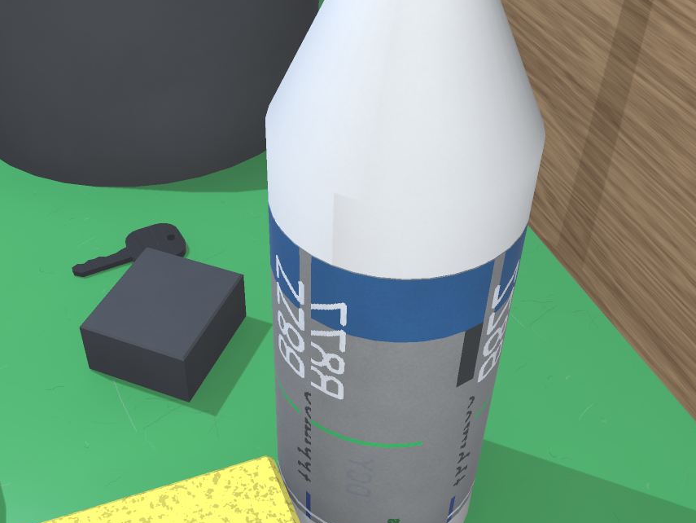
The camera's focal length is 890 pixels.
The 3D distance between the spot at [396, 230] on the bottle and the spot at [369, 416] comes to 0.063 meters.
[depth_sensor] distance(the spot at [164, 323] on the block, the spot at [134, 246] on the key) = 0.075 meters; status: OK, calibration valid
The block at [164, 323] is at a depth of 0.325 meters.
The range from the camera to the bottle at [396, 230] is 0.19 meters.
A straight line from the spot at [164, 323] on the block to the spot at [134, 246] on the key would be 0.075 meters long.
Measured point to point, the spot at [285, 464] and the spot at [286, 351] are 0.054 meters apart.
